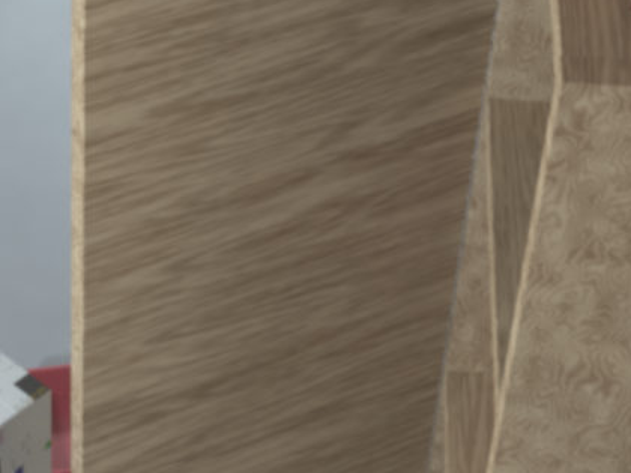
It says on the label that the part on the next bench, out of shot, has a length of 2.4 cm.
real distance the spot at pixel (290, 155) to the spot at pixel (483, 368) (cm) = 24.1
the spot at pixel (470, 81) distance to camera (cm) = 129.4
